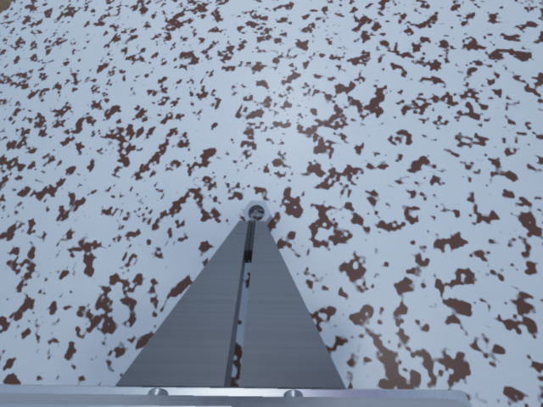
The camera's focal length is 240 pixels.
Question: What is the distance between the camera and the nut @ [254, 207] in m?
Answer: about 0.155 meters

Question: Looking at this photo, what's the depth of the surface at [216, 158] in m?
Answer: about 0.176 meters

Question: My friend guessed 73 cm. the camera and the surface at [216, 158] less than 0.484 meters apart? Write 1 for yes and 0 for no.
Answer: 1

